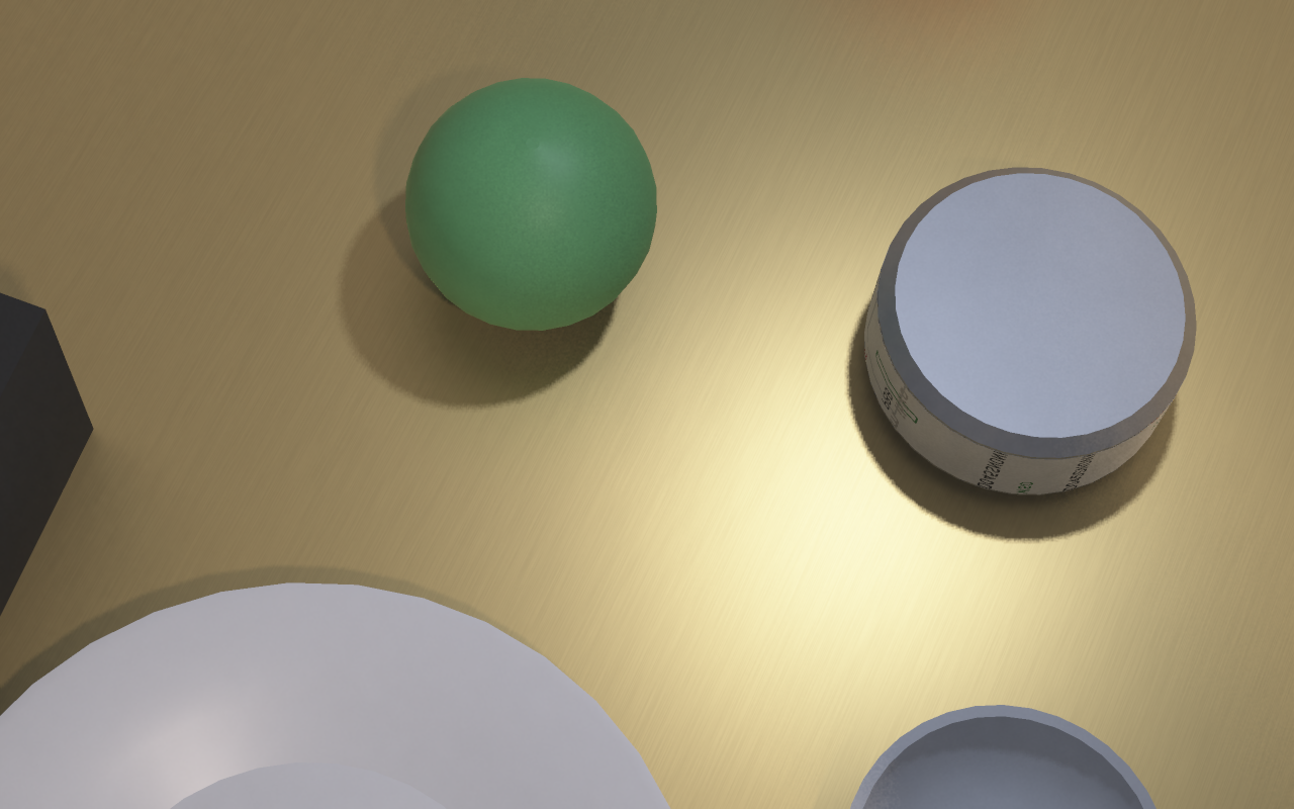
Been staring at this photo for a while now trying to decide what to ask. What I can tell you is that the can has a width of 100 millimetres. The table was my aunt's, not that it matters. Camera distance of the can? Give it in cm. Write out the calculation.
Actual size ≈ 10.0 cm (from the question)
Edges: (887, 253), (1168, 408)
Size in pixels = √((1168 - 887)² + (408 - 253)²) = 321 px
Focal length ≈ 2470 px
Distance from the camera = focal length × actual size / size in pixels = 2470 × 10.0 / 321 = 76.9 cm
